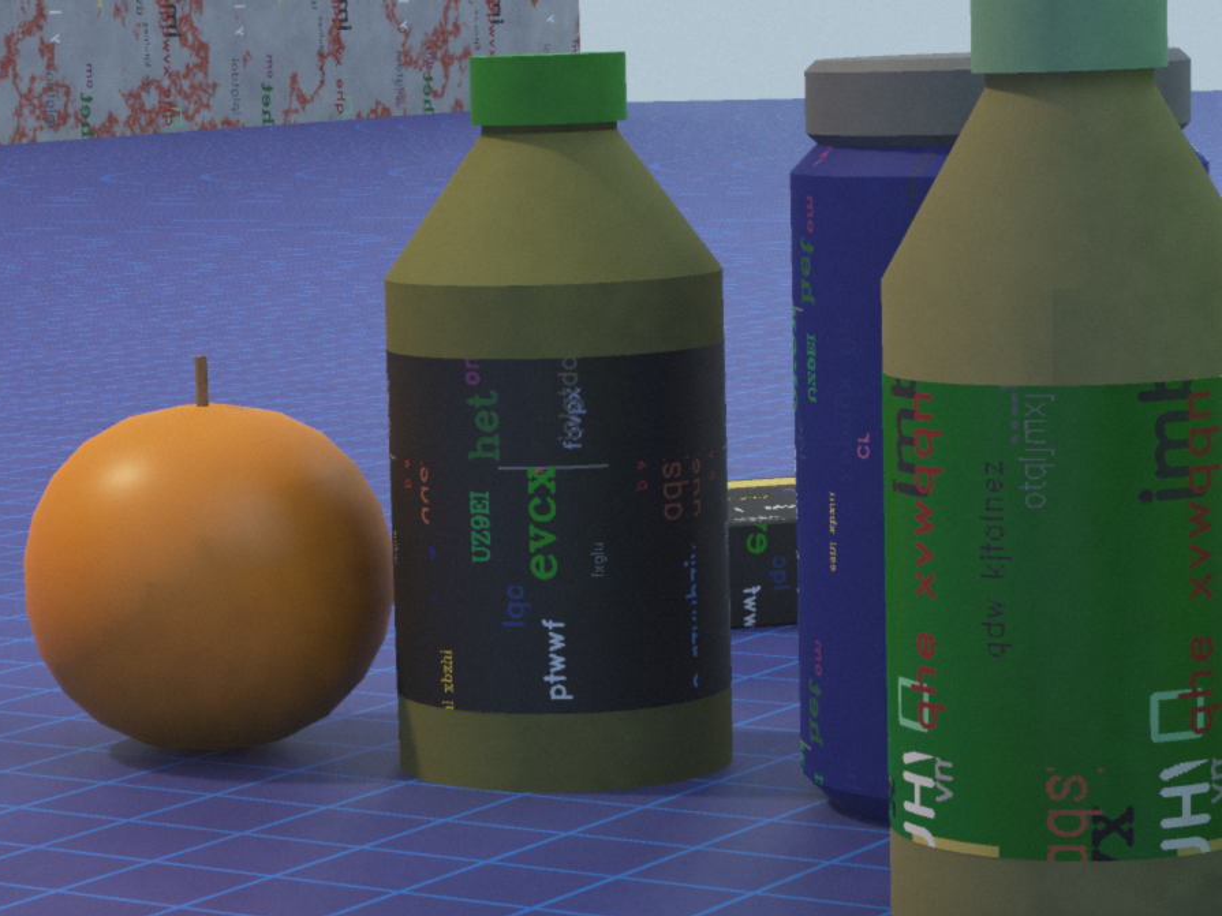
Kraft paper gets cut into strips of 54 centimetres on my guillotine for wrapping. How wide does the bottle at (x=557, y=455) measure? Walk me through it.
Distance from the camera ~ 75.5 cm
Edge pixels: (389, 427), (725, 418)
Span in the image = sqrt((725 - 389)**2 + (427 - 418)**2) = 336 px
Focal length ~ 3960 px
Real span = distance from the camera * span in the image / focal length = 75.5 * 336 / 3960 = 6.4 cm
